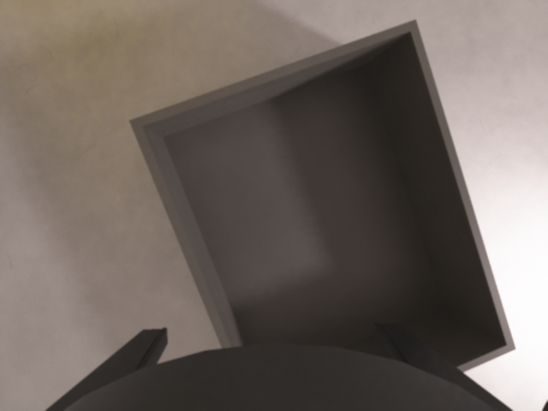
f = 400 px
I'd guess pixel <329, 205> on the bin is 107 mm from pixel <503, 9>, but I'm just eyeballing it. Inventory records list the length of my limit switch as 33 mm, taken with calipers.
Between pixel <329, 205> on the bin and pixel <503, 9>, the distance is 175 mm.
